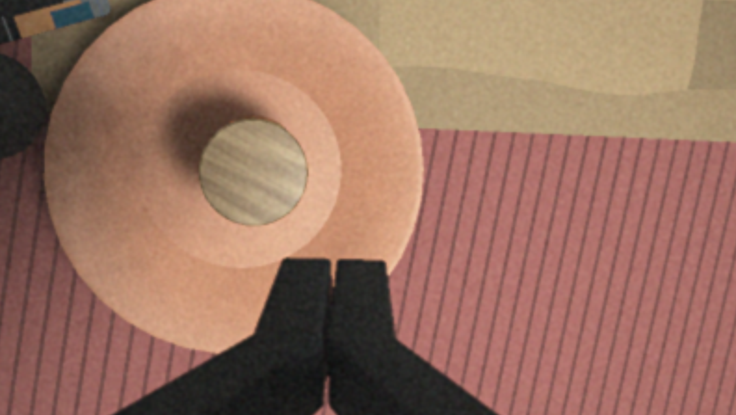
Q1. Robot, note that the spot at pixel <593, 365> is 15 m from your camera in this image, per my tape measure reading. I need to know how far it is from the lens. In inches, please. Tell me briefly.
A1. I think there's been a mix-up: it looks like 14.7 in, not 15 m.

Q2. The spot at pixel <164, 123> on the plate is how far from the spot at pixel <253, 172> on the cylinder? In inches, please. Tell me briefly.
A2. Around 2.6 in.

